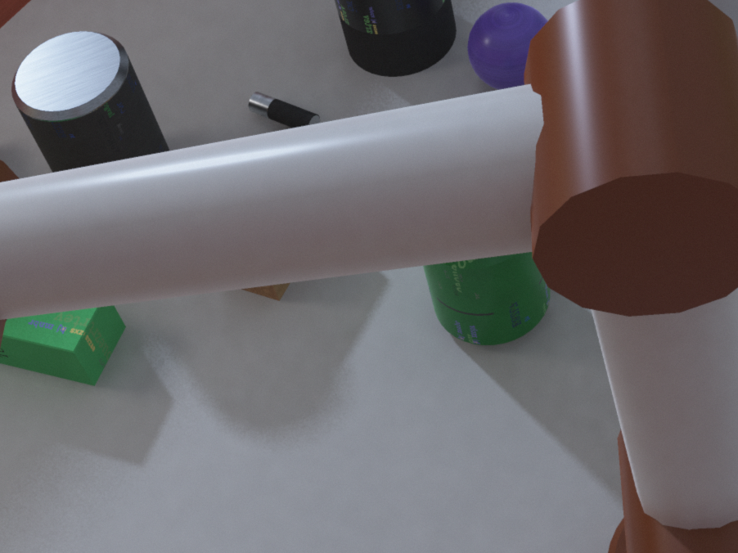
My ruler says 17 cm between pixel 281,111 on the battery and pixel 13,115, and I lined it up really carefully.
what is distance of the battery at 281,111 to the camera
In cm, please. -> approximately 82.2 cm
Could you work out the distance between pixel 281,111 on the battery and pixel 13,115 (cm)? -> 17 cm
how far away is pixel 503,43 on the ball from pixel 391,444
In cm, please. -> approximately 22.5 cm
